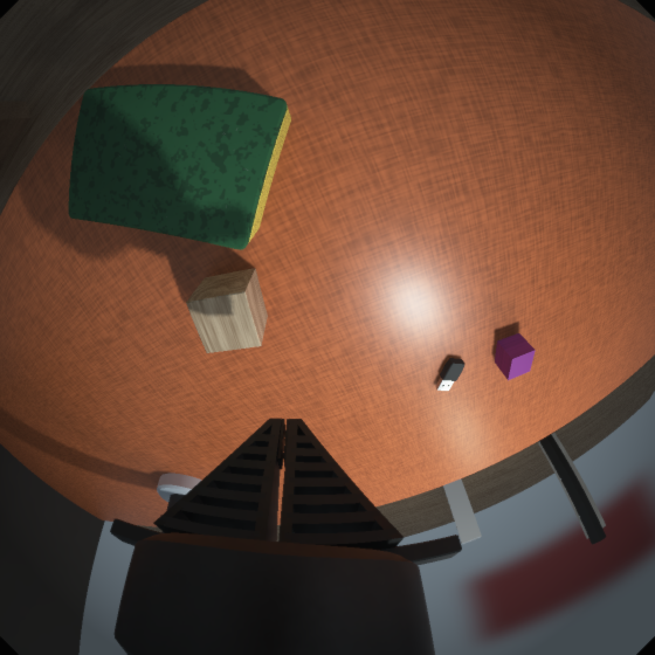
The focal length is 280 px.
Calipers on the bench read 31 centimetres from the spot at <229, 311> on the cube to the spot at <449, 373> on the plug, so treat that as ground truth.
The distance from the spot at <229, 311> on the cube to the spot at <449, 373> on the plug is 31 centimetres.
